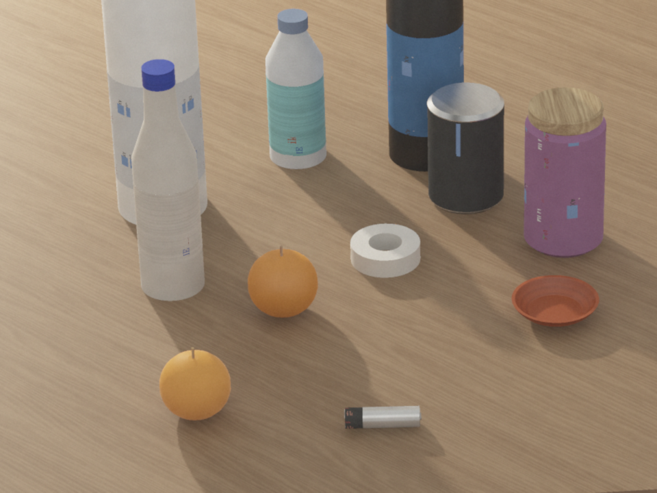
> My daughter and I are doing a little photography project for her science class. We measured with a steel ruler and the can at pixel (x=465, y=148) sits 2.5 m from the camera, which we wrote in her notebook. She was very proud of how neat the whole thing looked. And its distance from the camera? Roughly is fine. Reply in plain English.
Along the camera's viewing axis, the can at pixel (x=465, y=148) is 2.5 m out.
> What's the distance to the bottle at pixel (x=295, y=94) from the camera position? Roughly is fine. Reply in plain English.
Along the camera's viewing axis, the bottle at pixel (x=295, y=94) is 2.6 m out.
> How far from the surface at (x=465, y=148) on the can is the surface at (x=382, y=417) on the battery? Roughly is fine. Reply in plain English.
The surface at (x=382, y=417) on the battery and the surface at (x=465, y=148) on the can are 0.3 m apart.
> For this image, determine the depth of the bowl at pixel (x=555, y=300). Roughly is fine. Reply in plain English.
In camera coordinates, the bowl at pixel (x=555, y=300) has a depth of 2.4 m.
